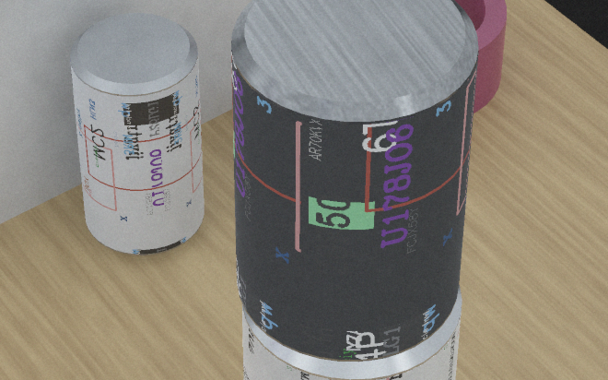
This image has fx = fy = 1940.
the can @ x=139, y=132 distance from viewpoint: 0.989 m.
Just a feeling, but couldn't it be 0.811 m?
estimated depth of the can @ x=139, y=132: 0.989 m.
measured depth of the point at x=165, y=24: 1.007 m.
